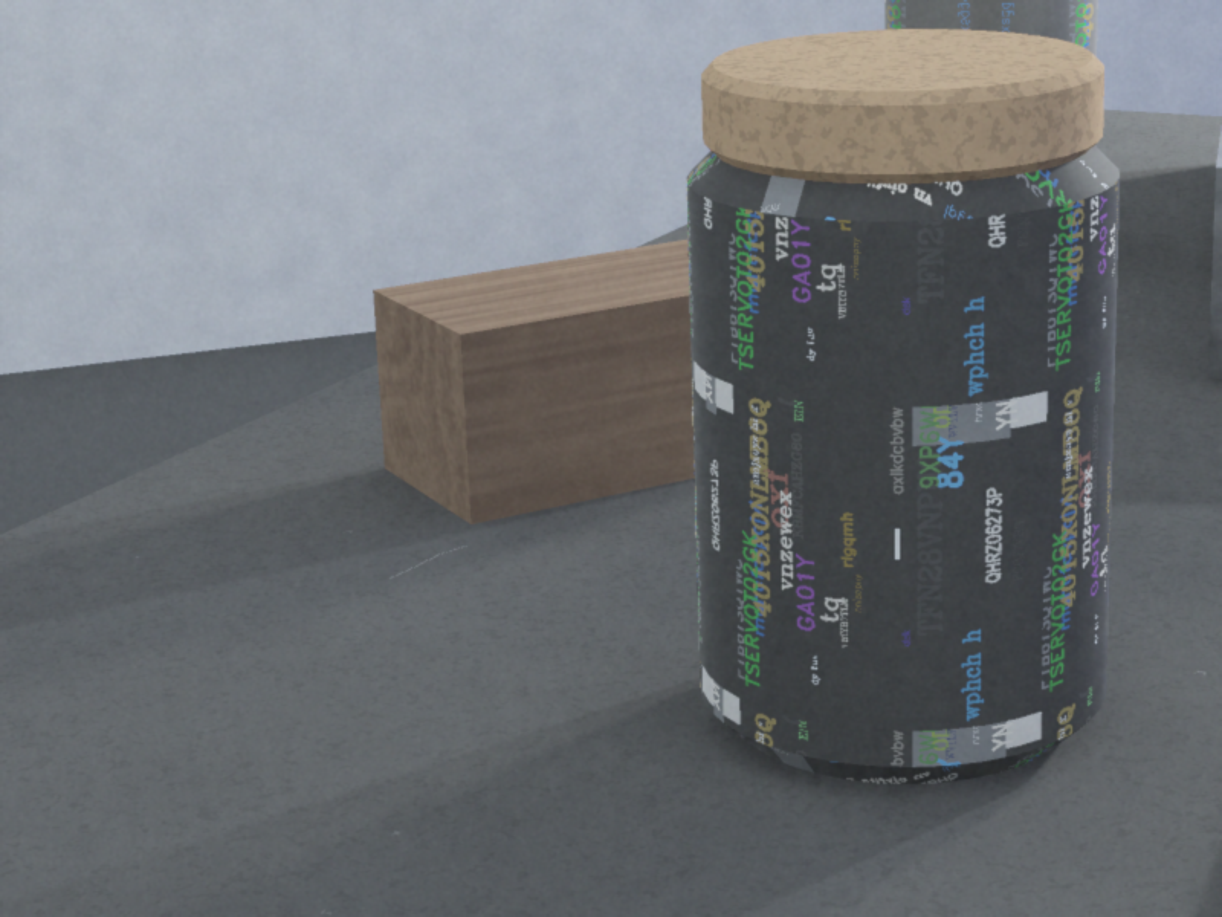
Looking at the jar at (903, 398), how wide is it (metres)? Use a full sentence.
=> The true width of the jar at (903, 398) is 0.07 meters.
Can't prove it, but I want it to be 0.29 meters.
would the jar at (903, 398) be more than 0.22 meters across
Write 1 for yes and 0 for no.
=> 0
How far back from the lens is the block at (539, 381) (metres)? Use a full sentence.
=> The distance between the lens and the block at (539, 381) is 0.58 meters.
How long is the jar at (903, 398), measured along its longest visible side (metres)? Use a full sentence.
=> The overall length of the jar at (903, 398) works out to 0.13 meters.
